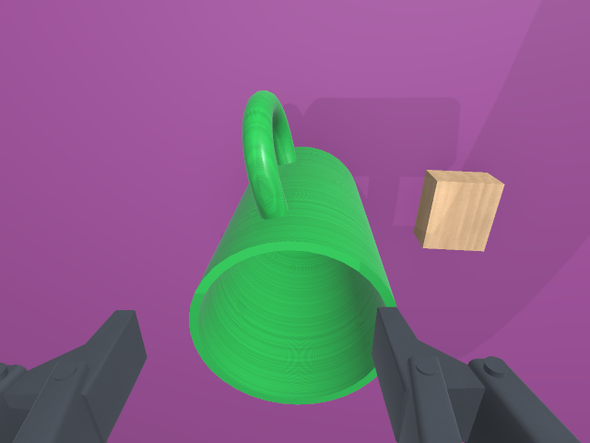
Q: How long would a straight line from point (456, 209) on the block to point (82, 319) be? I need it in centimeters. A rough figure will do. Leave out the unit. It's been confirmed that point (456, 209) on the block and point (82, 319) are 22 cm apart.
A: 22
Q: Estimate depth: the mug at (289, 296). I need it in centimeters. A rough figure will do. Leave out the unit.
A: 15
